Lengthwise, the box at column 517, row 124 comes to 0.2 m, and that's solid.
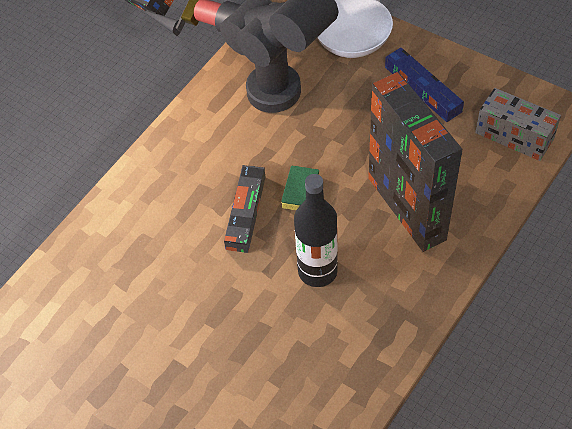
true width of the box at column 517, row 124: 0.13 m.
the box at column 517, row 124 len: 0.2 m.
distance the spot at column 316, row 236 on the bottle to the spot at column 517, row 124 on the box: 0.68 m.
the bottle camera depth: 2.26 m.
